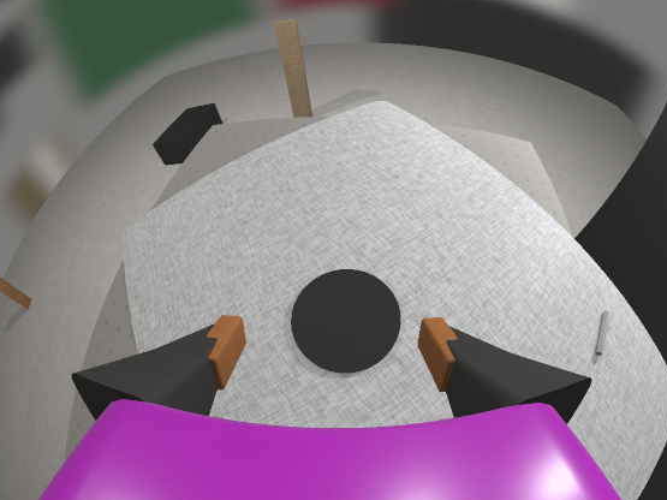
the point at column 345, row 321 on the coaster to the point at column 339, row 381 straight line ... 46 mm
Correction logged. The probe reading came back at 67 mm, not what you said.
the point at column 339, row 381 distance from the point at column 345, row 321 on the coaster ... 67 mm
